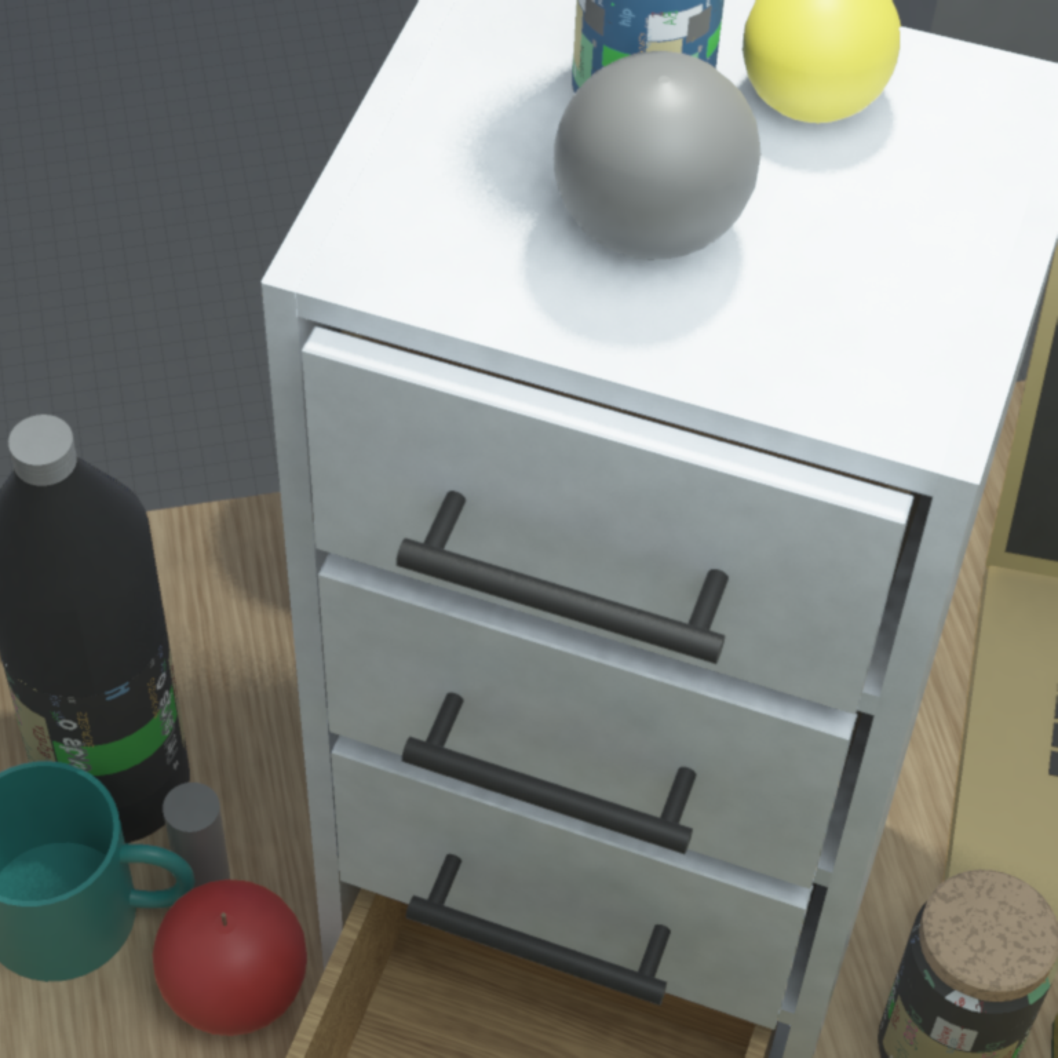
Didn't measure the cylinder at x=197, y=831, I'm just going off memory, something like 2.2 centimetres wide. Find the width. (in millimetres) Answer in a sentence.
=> In reality, the cylinder at x=197, y=831 is 29mm wide.
